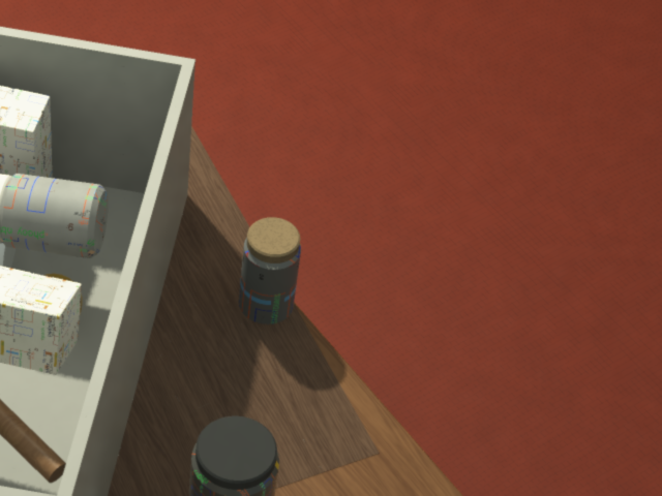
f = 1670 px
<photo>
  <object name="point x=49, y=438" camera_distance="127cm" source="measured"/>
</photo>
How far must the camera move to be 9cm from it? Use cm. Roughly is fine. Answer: That would be 118cm.
